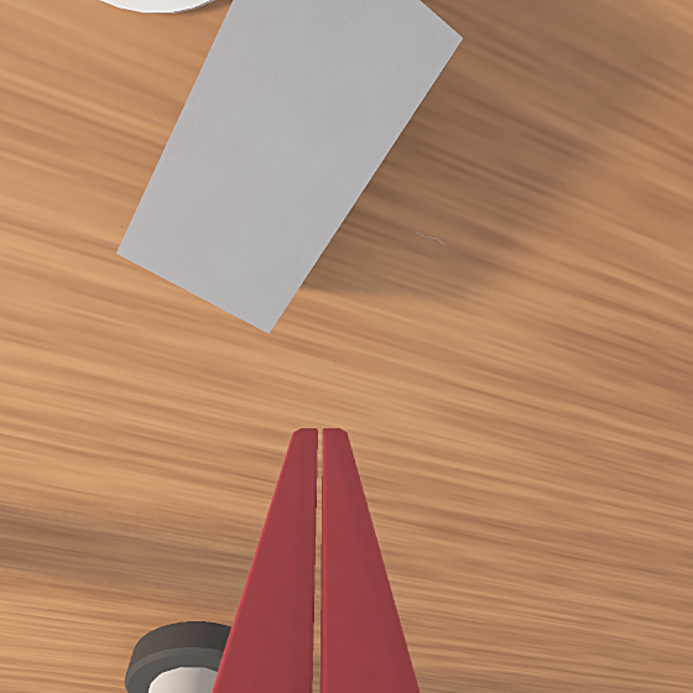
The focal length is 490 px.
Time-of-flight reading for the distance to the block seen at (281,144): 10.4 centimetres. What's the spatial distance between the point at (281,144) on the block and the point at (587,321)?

12 centimetres

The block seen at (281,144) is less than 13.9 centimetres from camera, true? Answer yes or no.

Yes

